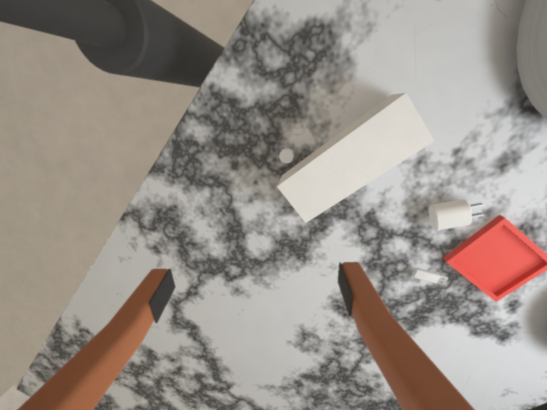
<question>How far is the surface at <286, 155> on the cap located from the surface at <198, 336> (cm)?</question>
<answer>approx 36.5 cm</answer>
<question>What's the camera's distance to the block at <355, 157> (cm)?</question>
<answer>Somewhere near 25.9 cm.</answer>
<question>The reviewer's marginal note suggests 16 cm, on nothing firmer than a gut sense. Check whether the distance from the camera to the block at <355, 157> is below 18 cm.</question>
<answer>no</answer>
